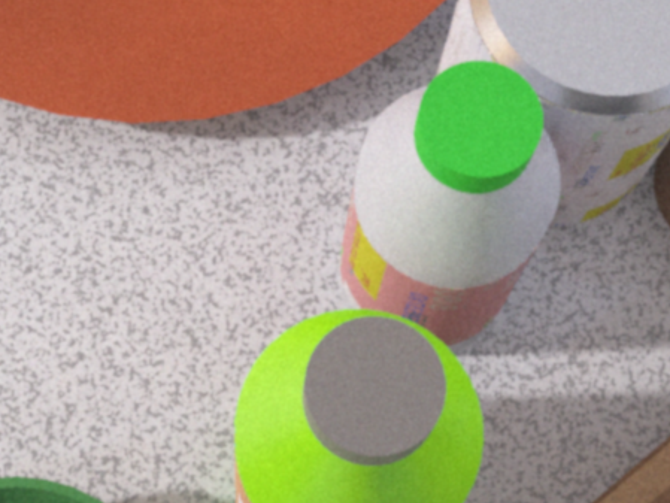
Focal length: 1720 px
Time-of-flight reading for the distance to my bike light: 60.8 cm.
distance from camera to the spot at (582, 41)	45.9 cm
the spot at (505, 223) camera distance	43.8 cm
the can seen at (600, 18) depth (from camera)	46.1 cm
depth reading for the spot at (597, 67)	45.7 cm
